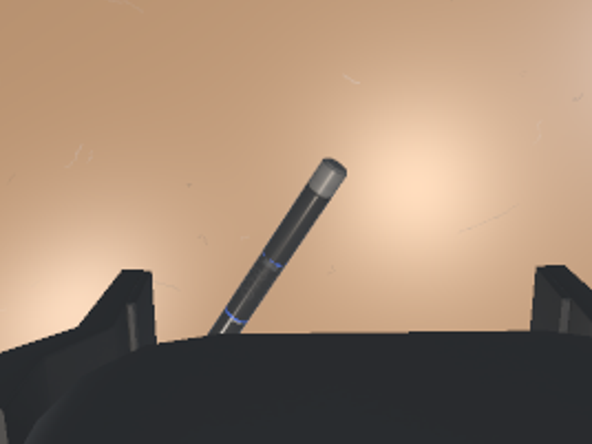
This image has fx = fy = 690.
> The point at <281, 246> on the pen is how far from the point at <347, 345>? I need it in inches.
5.3
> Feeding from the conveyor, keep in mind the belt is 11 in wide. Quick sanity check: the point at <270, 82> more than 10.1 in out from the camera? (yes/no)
no
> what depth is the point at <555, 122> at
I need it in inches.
7.6
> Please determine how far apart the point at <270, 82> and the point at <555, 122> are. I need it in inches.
3.3
